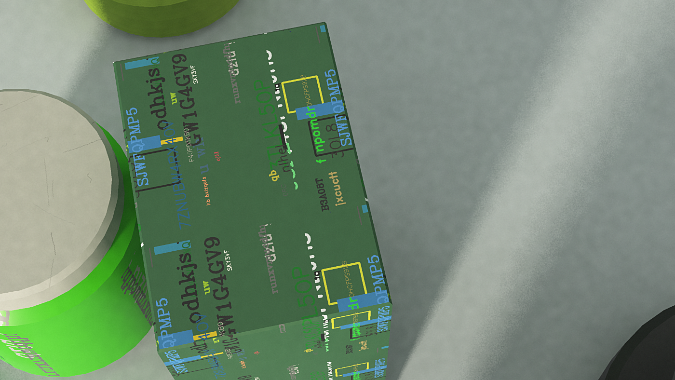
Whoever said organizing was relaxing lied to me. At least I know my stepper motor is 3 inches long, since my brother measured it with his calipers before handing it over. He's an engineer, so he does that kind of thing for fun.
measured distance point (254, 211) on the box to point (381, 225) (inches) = 7
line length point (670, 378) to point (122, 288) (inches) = 8
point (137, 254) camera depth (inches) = 17
